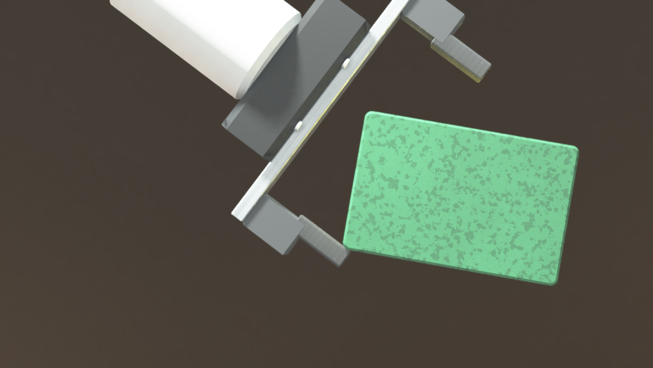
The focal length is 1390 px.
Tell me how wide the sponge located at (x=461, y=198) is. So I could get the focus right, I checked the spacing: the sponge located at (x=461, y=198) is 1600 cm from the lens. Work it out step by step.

1600 cm can't be right, so I'll go by the picture.
Depth ~ 58.8 cm
Opposite edges: (449, 267), (473, 128)
Span in the image = sqrt((473 - 449)**2 + (267 - 128)**2) = 141 px
Real span = depth * span in the image / focal length = 58.8 * 141 / 1390 = 6.0 cm
